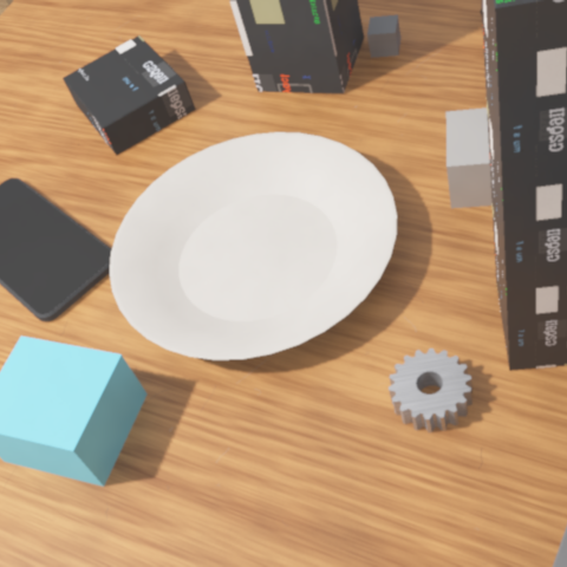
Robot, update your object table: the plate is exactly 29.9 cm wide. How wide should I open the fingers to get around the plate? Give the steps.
Physical span: about 29.9 cm, as given
There's nothing to calculate: the width is 29.9 cm.
